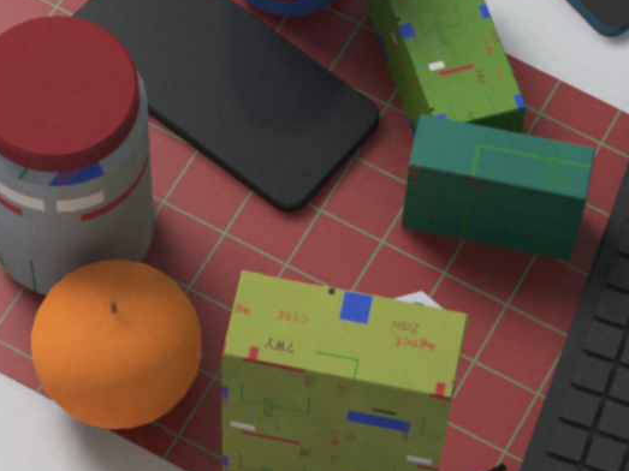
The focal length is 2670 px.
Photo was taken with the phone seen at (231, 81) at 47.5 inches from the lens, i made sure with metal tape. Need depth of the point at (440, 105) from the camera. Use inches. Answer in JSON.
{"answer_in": 45.6}

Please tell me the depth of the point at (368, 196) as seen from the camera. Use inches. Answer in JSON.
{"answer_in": 46.9}

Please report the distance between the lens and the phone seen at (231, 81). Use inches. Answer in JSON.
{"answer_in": 47.5}

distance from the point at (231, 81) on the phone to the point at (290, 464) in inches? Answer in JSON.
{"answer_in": 8.9}

